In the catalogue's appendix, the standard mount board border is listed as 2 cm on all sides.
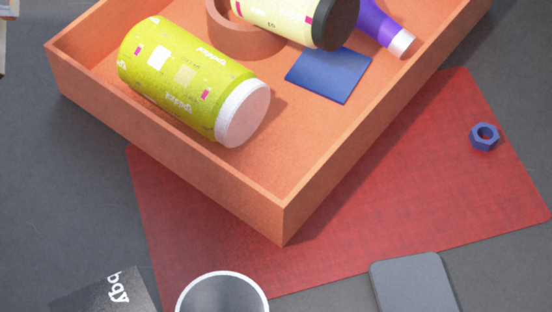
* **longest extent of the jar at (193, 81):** 16 cm.
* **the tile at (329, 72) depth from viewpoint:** 83 cm.
